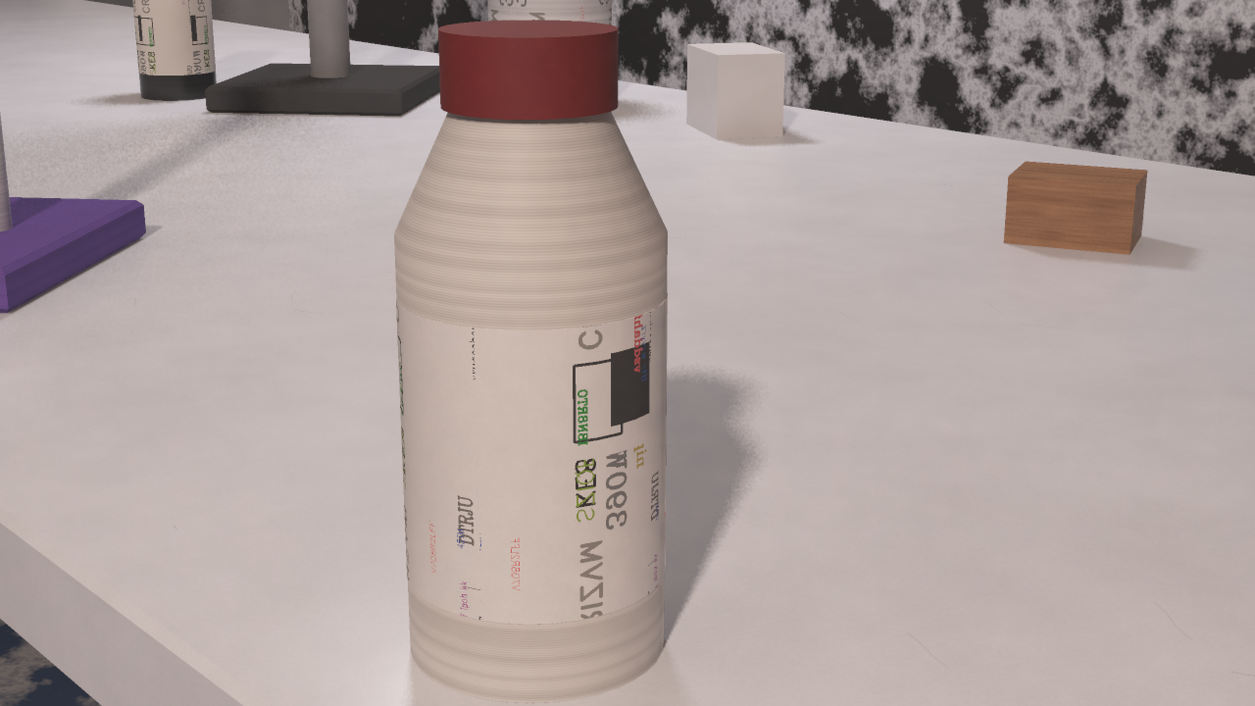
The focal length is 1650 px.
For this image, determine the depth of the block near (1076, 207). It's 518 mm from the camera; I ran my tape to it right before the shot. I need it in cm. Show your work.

Depth = 51.8 cm, as given
So the depth is 51.8 cm.
